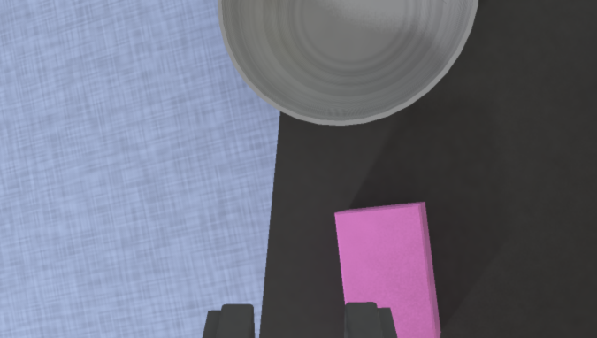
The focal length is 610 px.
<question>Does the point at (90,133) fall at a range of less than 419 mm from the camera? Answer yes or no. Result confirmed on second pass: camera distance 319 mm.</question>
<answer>Yes</answer>
